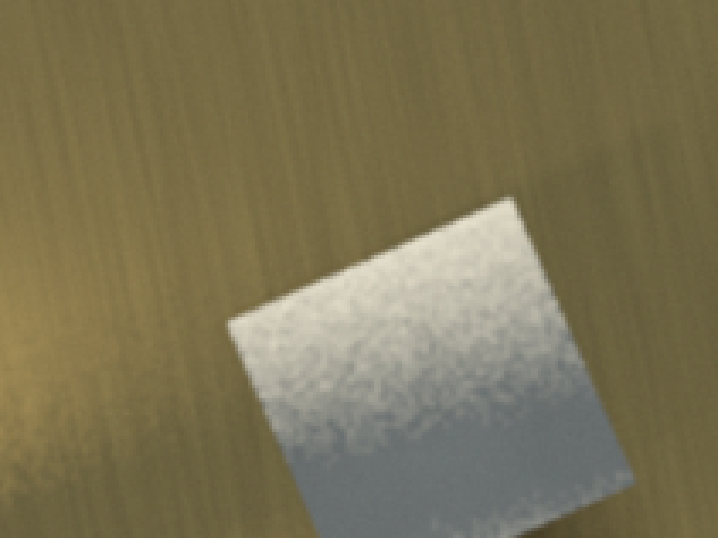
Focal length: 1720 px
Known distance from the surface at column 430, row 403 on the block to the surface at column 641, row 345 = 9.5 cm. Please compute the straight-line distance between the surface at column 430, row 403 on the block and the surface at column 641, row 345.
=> It comes to 9.5 cm.
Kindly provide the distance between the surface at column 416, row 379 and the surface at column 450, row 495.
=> Straight line: 2.9 cm.
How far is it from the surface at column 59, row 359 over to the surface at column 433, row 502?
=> Straight line: 13.5 cm.
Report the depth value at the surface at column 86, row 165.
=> It's 49.1 cm away.
